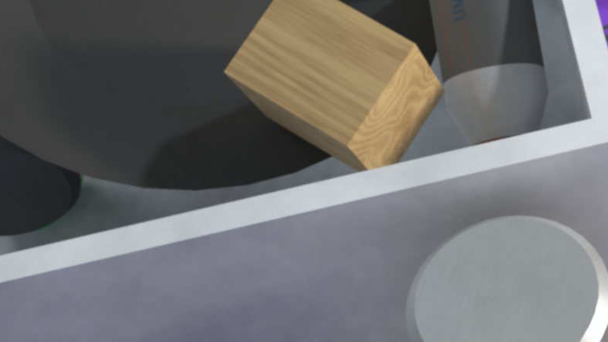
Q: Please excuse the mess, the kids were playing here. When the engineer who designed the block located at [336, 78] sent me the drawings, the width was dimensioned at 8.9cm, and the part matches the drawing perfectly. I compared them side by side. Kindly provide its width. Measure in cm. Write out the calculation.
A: Physical size = 8.9 cm, as given
There's nothing to calculate: the width is 8.9 cm.
